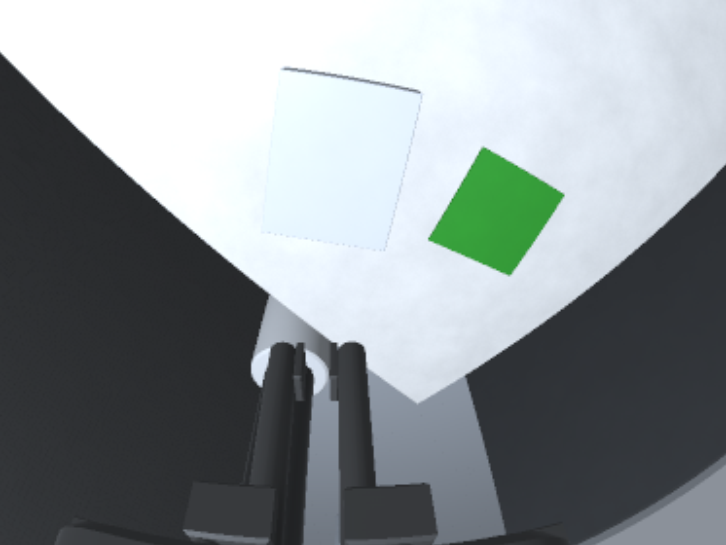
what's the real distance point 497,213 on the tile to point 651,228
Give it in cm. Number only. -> 20.3
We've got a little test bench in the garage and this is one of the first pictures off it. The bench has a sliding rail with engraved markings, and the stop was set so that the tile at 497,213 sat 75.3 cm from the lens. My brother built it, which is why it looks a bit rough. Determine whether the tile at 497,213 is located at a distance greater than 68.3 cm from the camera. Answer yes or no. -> Yes.
